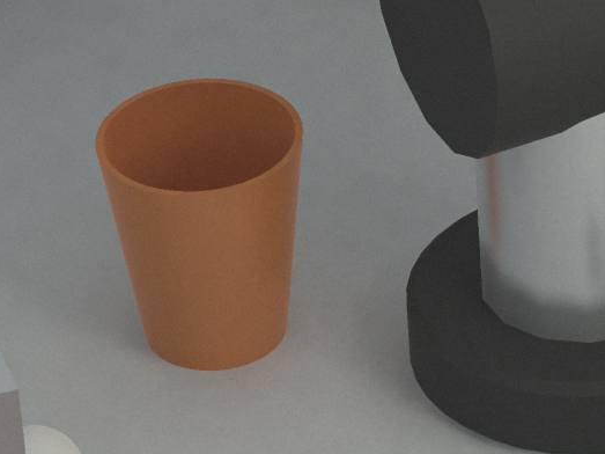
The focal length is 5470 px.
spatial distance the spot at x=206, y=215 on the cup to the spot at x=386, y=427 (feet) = 0.4
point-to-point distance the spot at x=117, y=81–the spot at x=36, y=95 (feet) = 0.1
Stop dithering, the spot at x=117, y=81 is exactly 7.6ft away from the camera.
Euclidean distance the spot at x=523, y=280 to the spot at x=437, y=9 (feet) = 0.4
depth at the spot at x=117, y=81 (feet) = 7.6
